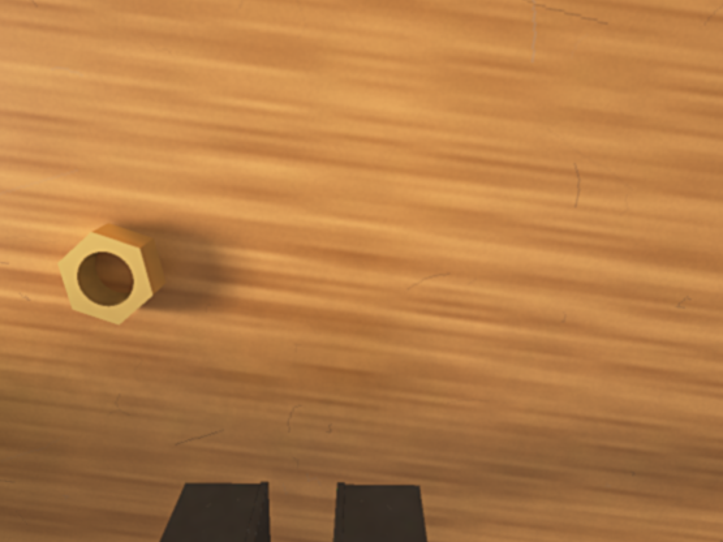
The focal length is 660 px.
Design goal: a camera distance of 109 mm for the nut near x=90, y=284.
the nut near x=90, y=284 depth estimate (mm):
129
